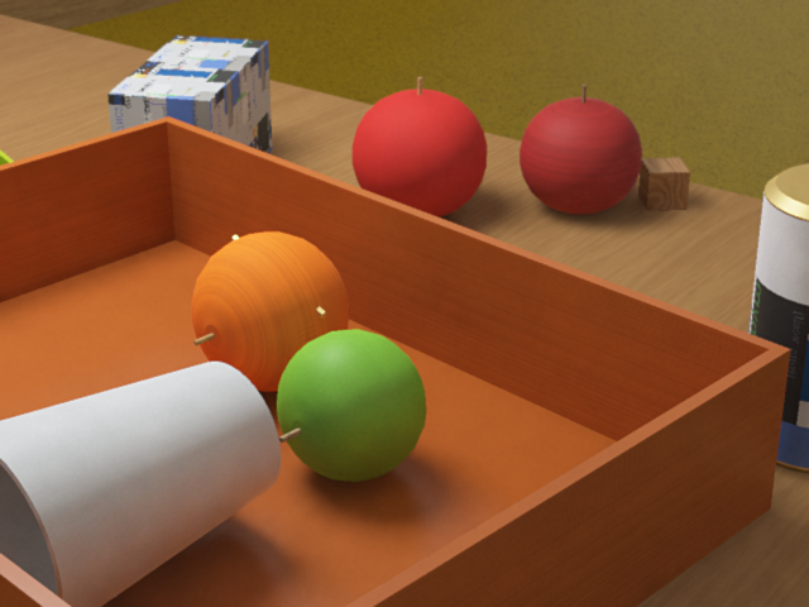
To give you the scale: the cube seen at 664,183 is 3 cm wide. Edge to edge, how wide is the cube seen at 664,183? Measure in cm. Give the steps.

Physical size = 3.0 cm (given)
There's nothing to calculate: the width is 3.0 cm.
